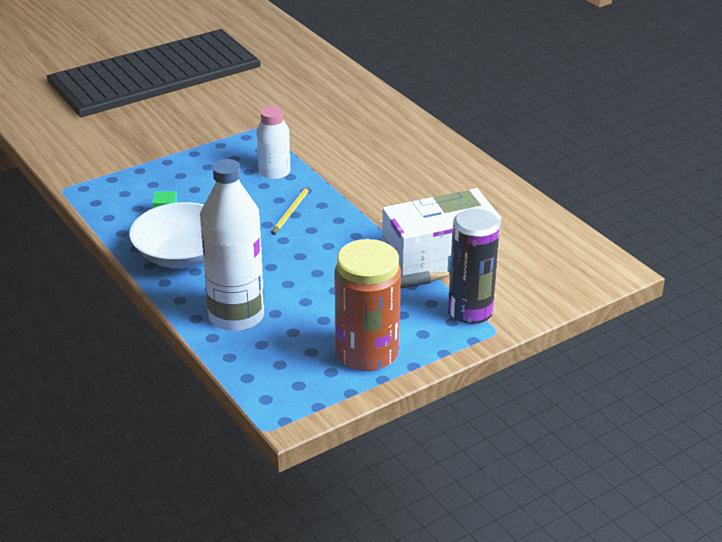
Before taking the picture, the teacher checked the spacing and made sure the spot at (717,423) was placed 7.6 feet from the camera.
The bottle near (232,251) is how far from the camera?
4.7 feet
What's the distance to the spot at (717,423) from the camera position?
7.6 feet
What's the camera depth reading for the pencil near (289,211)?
5.6 feet
